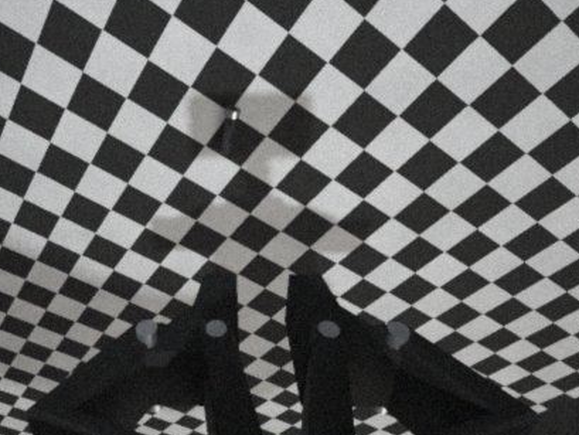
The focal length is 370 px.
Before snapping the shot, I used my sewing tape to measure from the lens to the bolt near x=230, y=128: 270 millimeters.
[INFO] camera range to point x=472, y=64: 272 millimeters
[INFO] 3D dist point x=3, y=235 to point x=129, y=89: 209 millimeters
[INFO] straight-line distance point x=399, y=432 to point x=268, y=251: 417 millimeters
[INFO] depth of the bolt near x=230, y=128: 270 millimeters
